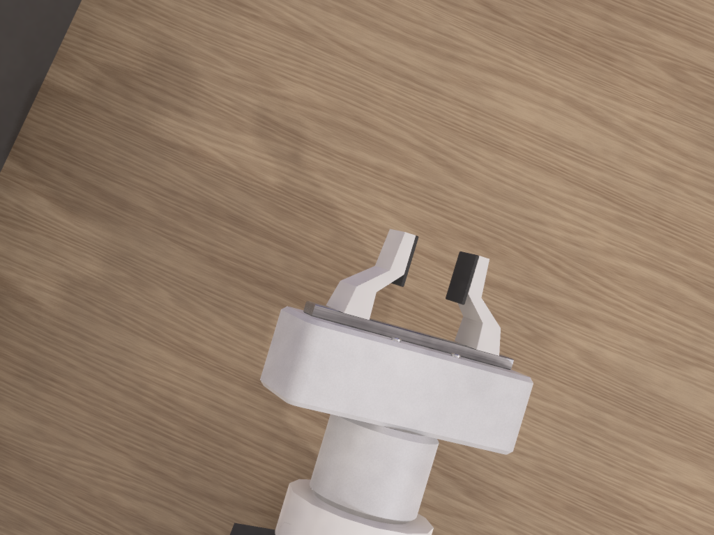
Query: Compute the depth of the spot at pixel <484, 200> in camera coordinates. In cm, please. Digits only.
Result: 62.6
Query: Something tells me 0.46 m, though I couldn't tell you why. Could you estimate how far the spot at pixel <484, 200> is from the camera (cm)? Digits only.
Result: 62.6
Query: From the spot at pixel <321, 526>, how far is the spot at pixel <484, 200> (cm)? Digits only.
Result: 22.7
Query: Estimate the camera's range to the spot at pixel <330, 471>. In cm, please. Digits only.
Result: 51.1
